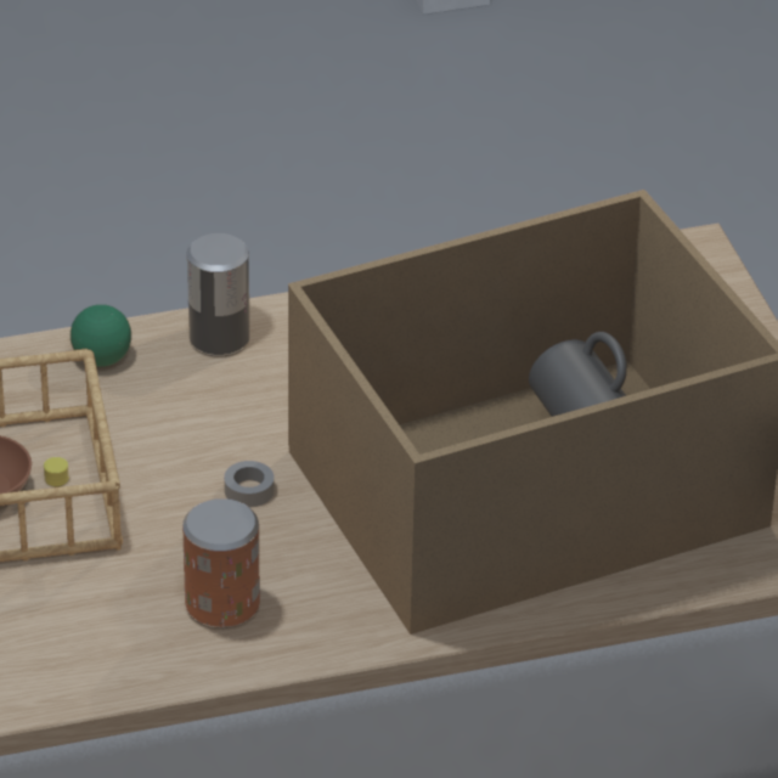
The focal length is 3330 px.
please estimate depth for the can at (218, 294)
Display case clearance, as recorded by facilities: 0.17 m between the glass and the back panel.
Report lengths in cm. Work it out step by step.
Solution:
Real size ≈ 13.3 cm
Endpoints: (217, 233), (219, 355)
Apparent size = √((219 - 217)² + (355 - 233)²) = 122 px
Distance = focal length × real size / apparent size = 3330 × 13.3 / 122 = 363.0 cm
